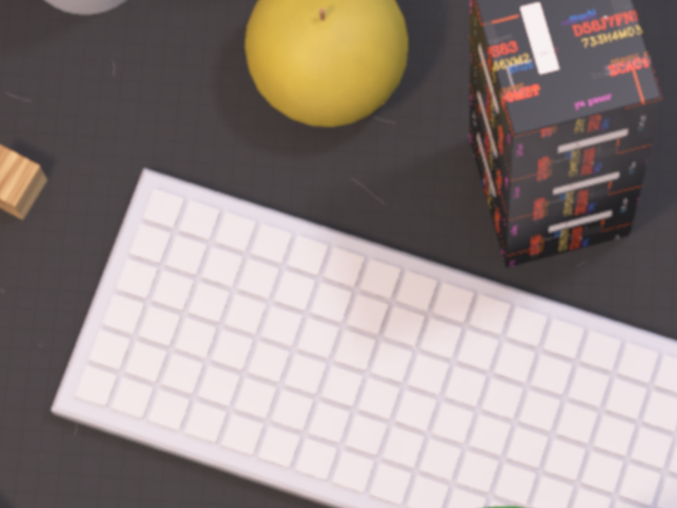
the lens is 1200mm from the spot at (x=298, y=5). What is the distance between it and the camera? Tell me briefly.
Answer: 1200mm, as you mentioned.
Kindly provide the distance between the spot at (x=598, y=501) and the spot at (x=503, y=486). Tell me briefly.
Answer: Straight line: 46mm.
